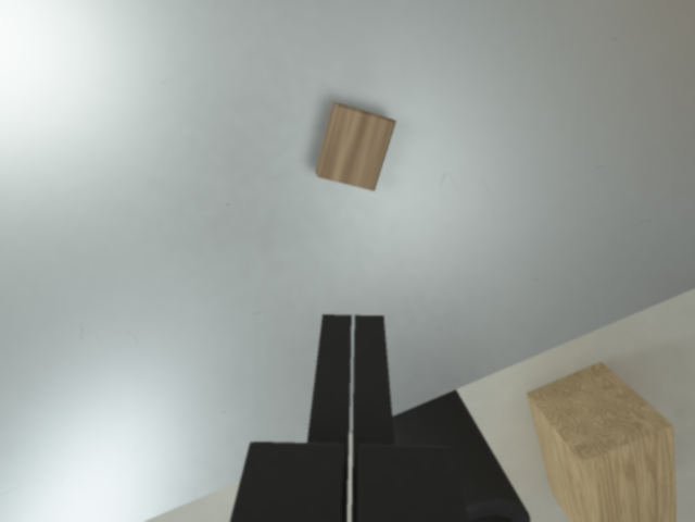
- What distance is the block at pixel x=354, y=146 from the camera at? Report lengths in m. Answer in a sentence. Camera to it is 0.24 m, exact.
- The range from the camera to the block at pixel x=354, y=146 is 0.24 m.
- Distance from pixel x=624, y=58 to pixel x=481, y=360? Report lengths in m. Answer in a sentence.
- The 3D distance between pixel x=481, y=360 and pixel x=624, y=58 comes to 0.231 m.
